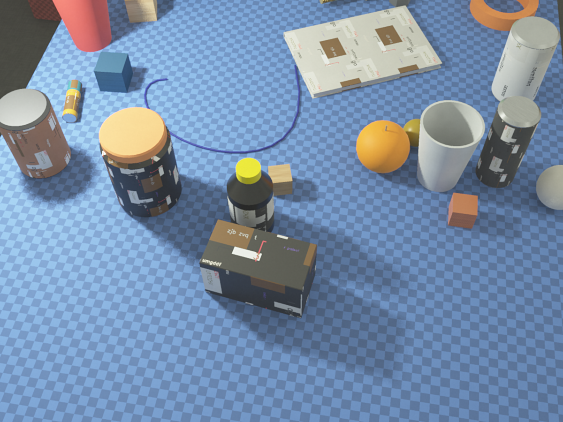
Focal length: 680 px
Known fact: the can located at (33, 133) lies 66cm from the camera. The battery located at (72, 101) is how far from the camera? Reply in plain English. 75.9cm.
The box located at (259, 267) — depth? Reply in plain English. That's 59cm.
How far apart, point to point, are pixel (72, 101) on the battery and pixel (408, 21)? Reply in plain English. 41.1cm
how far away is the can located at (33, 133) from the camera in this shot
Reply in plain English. According to the information above, 66cm.
